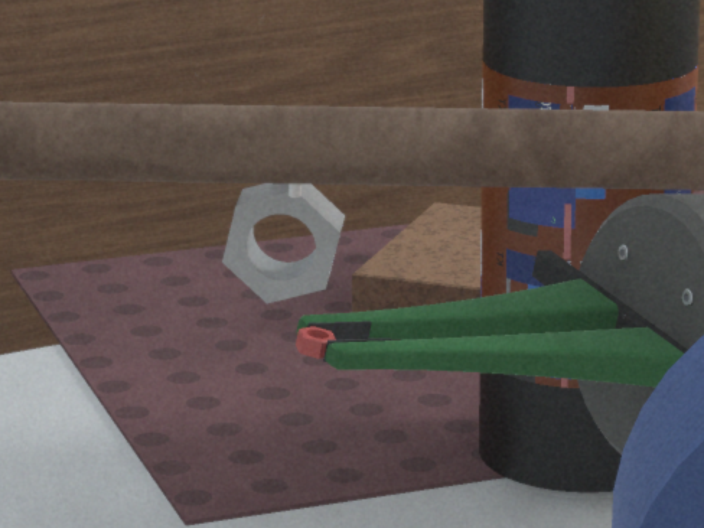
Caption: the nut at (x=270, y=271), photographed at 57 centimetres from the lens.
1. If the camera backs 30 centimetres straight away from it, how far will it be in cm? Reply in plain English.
That comes to 87 centimetres.
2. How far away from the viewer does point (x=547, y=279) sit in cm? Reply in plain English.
It's 98.3 centimetres away.
